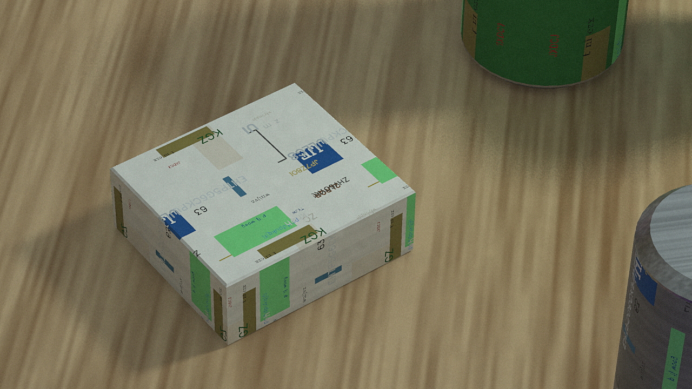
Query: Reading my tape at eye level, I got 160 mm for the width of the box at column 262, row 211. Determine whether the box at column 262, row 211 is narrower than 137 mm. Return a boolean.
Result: False
